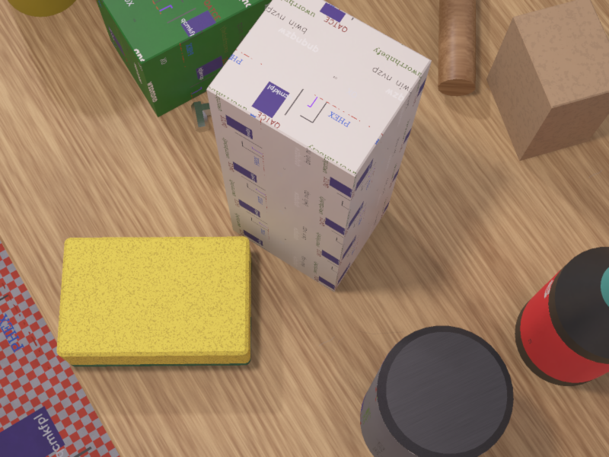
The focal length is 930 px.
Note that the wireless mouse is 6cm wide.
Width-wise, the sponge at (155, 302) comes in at 8cm.
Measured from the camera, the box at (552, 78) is 54cm away.
